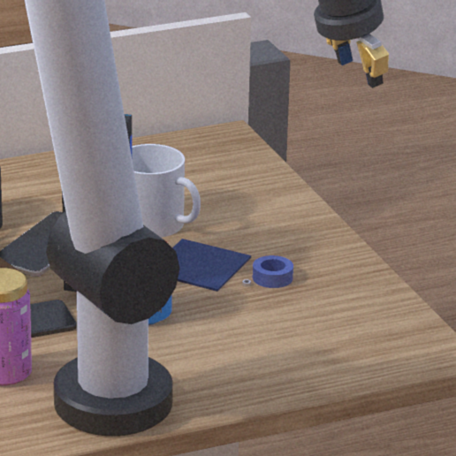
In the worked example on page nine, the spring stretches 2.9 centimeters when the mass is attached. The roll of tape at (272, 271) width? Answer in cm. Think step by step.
Distance: about 262.4 cm
Edge pixels: (253, 271), (292, 271)
Apparent size = 292 - 253 = 39 px
Focal length: about 2090 px
Real size = distance * apparent size / focal length = 262.4 * 39 / 2090 = 4.9 cm
